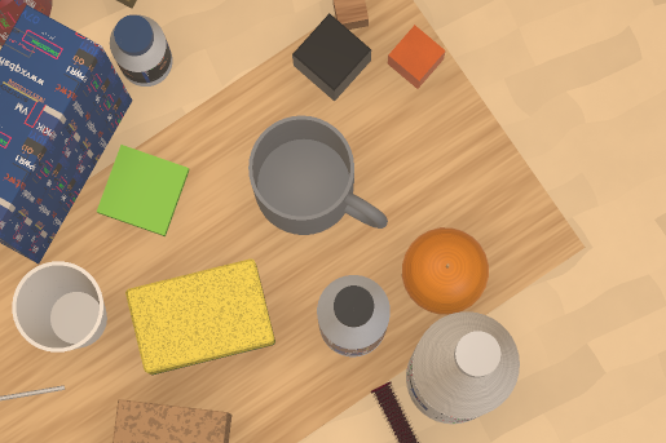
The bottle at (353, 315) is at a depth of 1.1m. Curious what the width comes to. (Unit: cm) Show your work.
Distance from the camera = 110.0 cm (given)
Edges: (317, 315), (389, 315)
Size in the image = 389 − 317 = 72 px
Focal length ≈ 1900 px
Real size = distance from the camera × size in the image / focal length = 110.0 × 72 / 1900 = 4.2 cm
